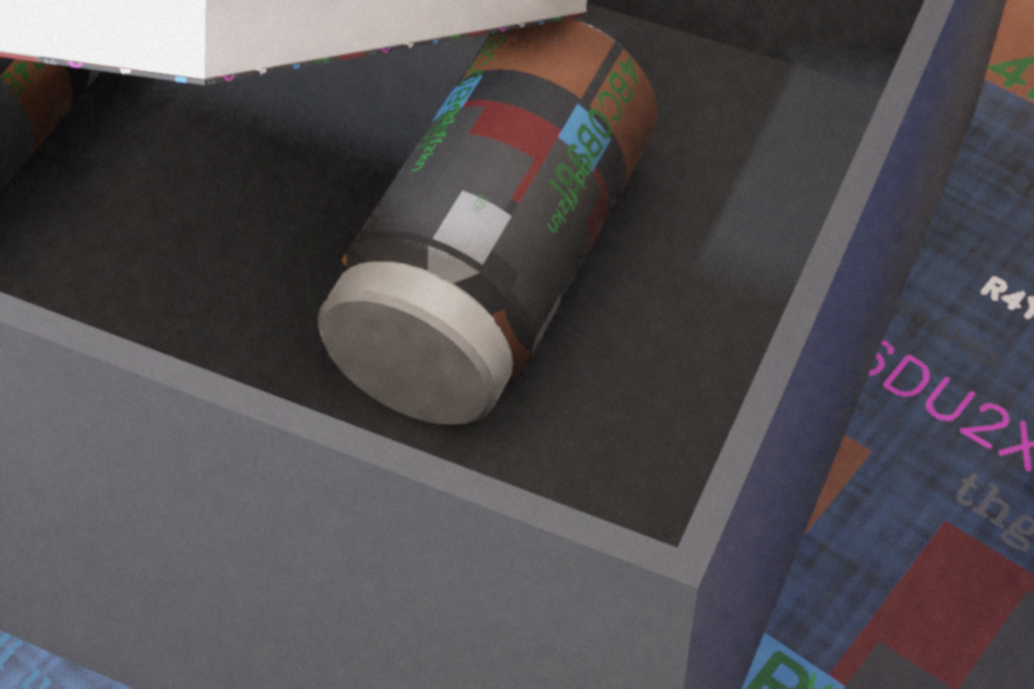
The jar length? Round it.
The span of the jar along its longest direction is 13cm.

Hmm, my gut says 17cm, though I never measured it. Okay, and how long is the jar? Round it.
The overall length of the jar works out to 13cm.

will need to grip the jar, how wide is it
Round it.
The span of the jar from edge to edge is 6cm.

